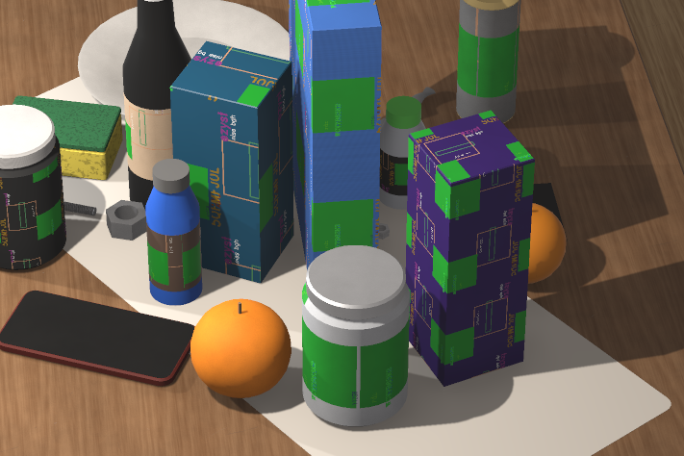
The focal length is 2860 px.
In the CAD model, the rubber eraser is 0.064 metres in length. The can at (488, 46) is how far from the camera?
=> Approximately 2.51 metres
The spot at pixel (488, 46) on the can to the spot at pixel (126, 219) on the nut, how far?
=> Approximately 0.35 metres
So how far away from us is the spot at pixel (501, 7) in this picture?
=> Approximately 2.49 metres
